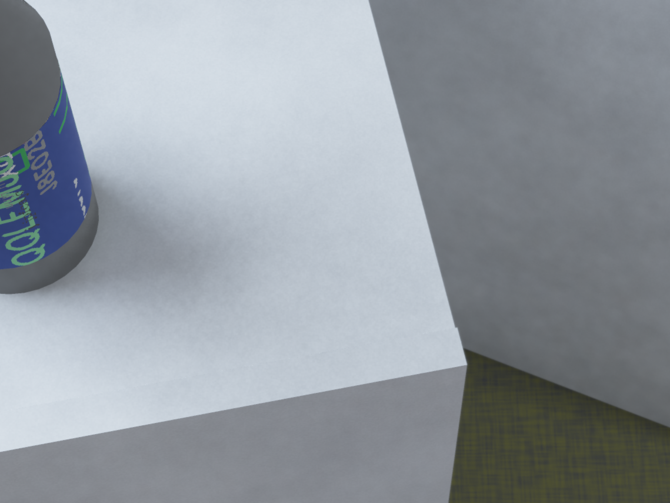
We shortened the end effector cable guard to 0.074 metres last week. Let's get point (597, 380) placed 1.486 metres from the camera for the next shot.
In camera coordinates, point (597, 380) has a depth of 1.07 metres.
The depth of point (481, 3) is 0.788 metres.
